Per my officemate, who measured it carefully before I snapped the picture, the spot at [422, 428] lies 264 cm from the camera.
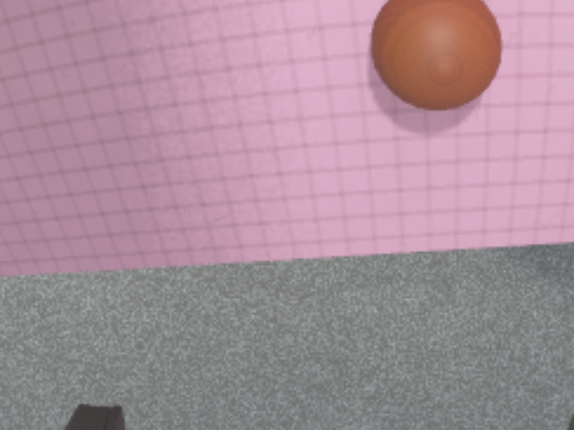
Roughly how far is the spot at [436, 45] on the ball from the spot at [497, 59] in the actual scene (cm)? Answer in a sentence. Going straight from the spot at [436, 45] on the ball to the spot at [497, 59] covers 4.6 cm.
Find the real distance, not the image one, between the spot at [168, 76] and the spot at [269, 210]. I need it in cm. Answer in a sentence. Between the spot at [168, 76] and the spot at [269, 210], the distance is 14.1 cm.
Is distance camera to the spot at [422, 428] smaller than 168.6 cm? Nope
